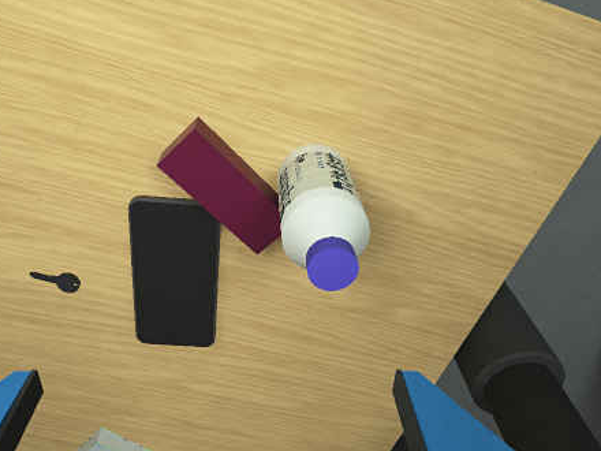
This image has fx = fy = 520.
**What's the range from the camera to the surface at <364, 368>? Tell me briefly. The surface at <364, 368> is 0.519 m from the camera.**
0.519 m.

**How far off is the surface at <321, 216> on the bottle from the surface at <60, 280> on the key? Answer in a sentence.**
I get 0.262 m.

